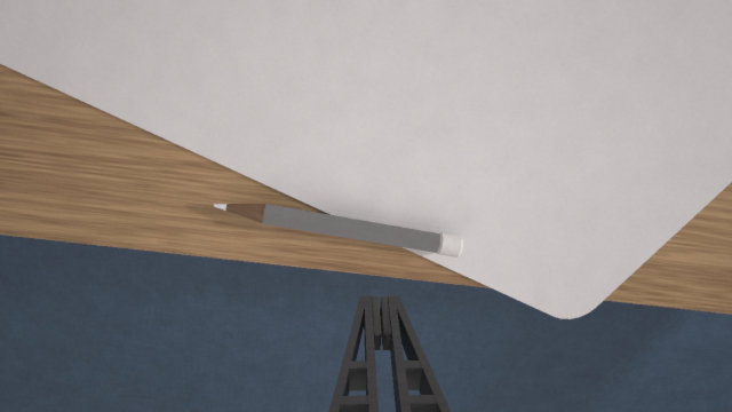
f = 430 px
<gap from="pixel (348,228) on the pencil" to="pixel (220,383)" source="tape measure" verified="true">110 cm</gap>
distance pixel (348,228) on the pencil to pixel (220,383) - 110 cm
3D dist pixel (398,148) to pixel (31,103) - 12.3 cm
